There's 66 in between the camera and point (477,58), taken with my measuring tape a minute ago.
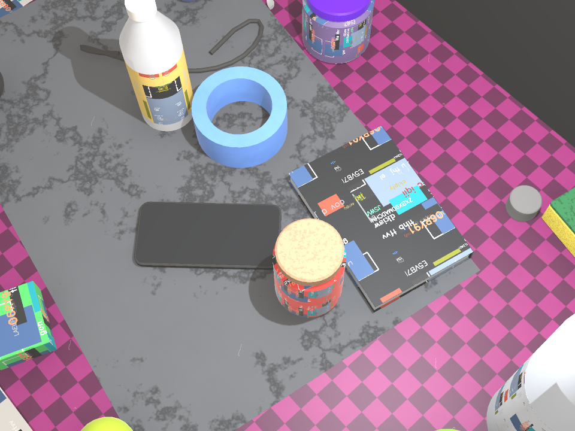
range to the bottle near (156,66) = 42.4 in.
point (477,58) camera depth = 66 in.
